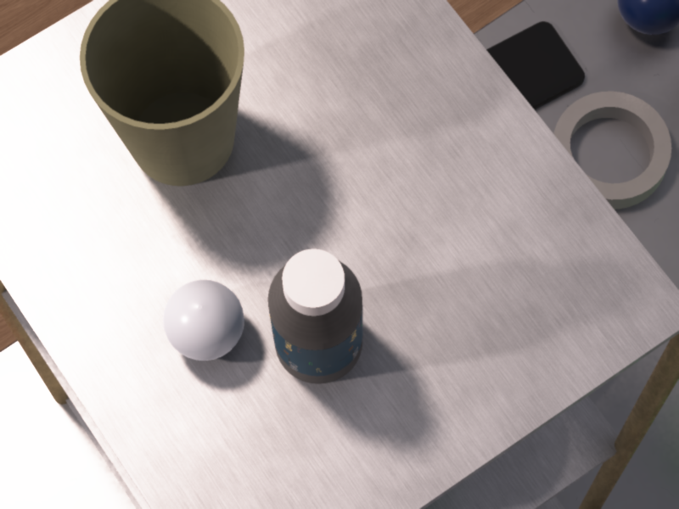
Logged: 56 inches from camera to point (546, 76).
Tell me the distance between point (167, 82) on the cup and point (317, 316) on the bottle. 6.8 inches
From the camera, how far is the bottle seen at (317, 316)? 29.4 inches
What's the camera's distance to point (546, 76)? 56 inches
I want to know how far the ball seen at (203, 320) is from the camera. 31.1 inches
